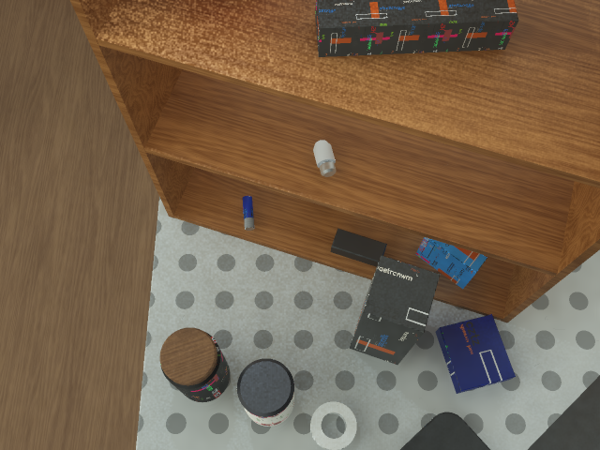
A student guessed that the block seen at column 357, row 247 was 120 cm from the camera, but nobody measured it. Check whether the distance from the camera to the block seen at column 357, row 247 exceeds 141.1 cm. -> No.
